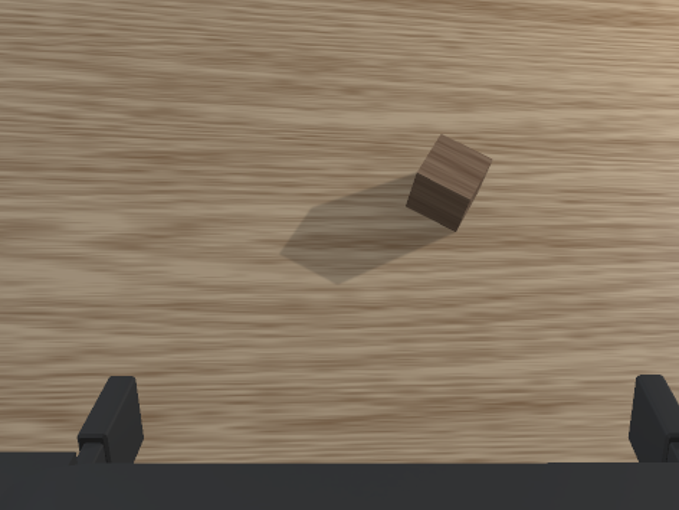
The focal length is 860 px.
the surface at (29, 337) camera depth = 363 mm
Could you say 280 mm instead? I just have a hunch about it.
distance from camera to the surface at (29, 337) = 363 mm
